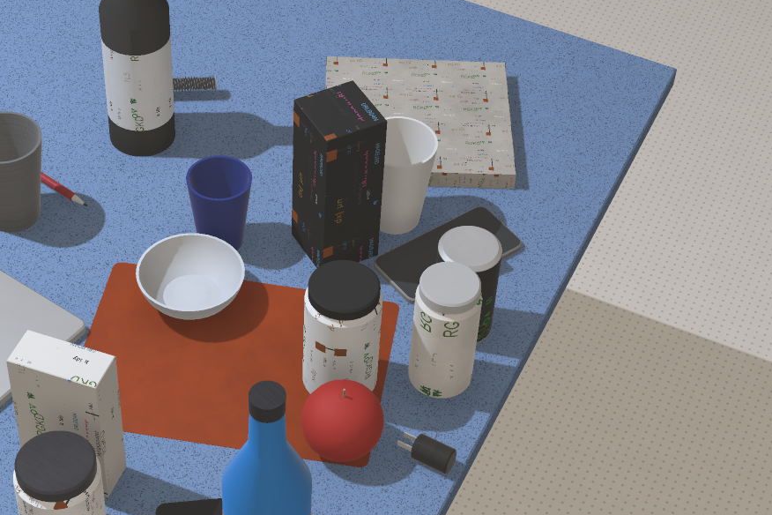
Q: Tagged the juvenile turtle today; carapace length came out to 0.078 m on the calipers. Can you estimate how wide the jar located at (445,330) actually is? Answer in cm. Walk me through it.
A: Distance from the camera: about 168.7 cm
Edge pixels: (412, 326), (477, 333)
Apparent span = sqrt((477 - 412)^2 + (333 - 326)^2) = 65 px
Focal length: about 1700 px
Physical span = distance from the camera * apparent span / focal length = 168.7 * 65 / 1700 = 6.5 cm
